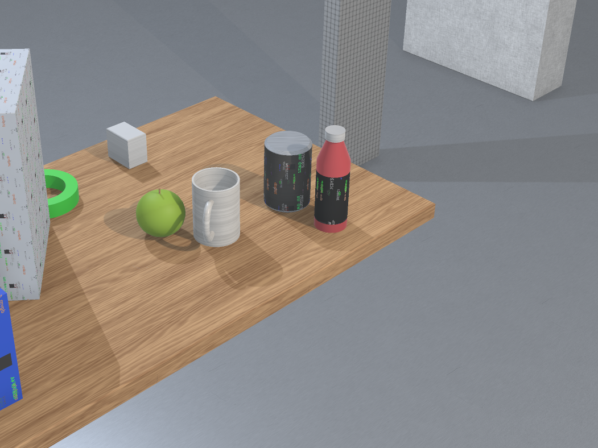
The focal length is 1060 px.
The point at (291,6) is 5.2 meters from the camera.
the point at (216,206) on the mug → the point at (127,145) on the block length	0.4 meters
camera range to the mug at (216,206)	2 meters
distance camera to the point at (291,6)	5.2 meters
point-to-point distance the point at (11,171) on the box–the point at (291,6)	3.6 meters
